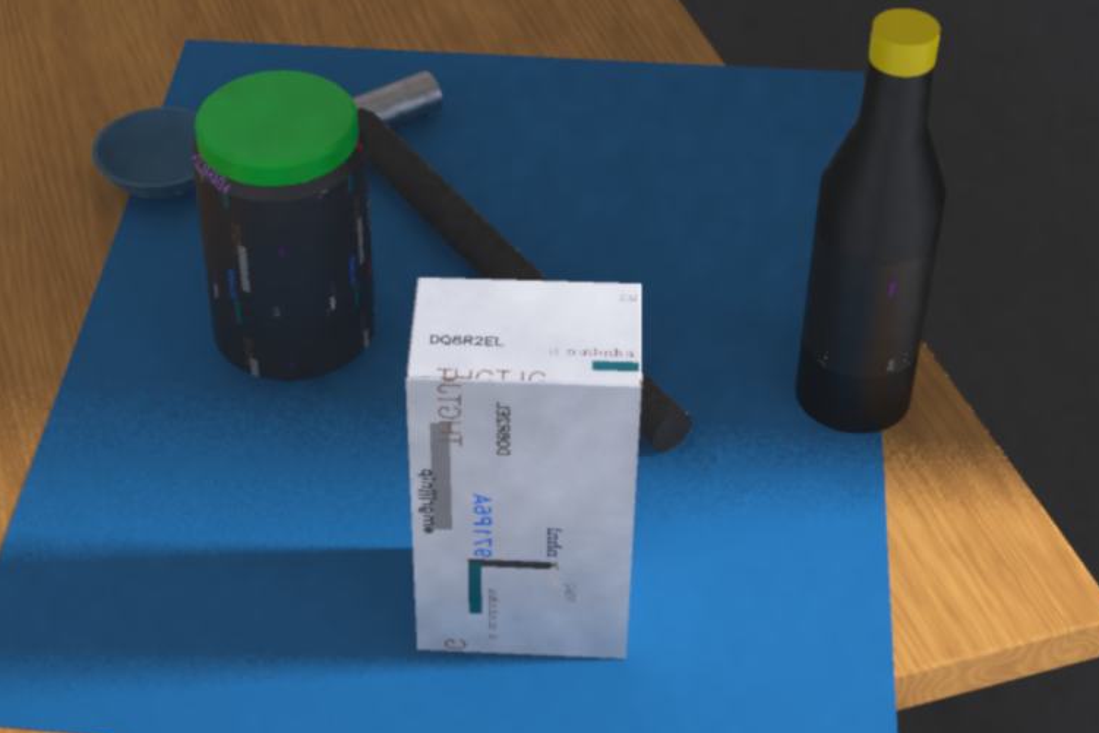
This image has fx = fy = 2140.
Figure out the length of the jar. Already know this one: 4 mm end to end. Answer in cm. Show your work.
4 mm can't be right, so I'll go by the picture.
Distance from the camera ~ 111.9 cm
Edge pixels: (270, 72), (304, 379)
Size in the image = sqrt((304 - 270)**2 + (379 - 72)**2) = 309 px
Real size = distance from the camera * size in the image / focal length = 111.9 * 309 / 2140 = 16.2 cm
